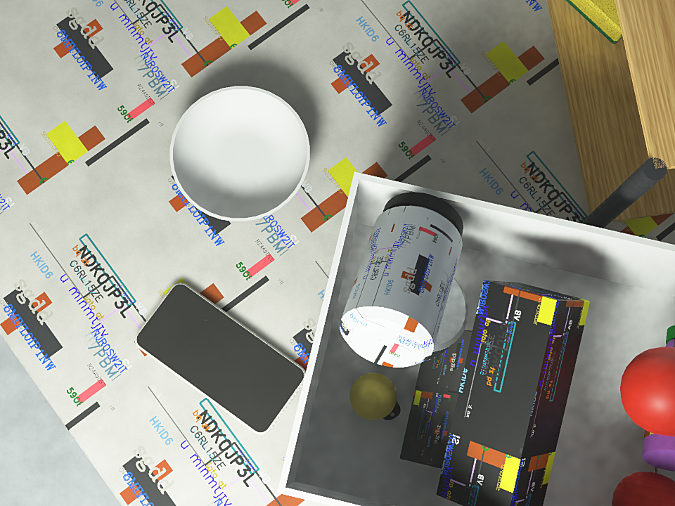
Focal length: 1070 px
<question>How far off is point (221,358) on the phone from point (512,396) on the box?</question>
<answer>29cm.</answer>
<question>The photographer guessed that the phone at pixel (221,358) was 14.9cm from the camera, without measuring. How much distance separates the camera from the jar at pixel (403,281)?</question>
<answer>79.7cm.</answer>
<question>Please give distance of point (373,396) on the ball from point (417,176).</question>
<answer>22.4cm.</answer>
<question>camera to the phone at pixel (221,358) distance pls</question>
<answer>99.9cm.</answer>
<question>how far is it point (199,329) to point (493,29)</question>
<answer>41.4cm.</answer>
